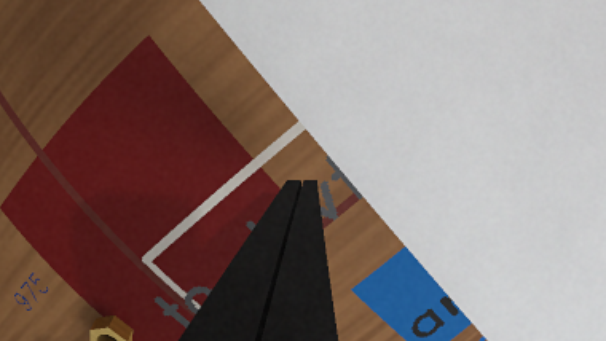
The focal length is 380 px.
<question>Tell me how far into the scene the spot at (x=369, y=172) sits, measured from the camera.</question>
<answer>Relative to the camera, the spot at (x=369, y=172) sits at a depth of 129 mm.</answer>
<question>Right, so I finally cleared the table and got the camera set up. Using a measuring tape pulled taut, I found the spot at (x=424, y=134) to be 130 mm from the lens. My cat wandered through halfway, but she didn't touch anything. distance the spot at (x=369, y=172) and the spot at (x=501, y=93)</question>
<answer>As the crow flies, the spot at (x=369, y=172) to the spot at (x=501, y=93) is 59 mm.</answer>
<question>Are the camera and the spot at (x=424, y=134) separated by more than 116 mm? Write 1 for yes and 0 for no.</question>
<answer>1</answer>
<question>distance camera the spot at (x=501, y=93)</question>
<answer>Along the camera's viewing axis, the spot at (x=501, y=93) is 129 mm out.</answer>
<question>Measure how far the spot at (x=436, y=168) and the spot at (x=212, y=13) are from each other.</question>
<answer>In the real scene, the spot at (x=436, y=168) and the spot at (x=212, y=13) are separated by 94 mm, point to point.</answer>
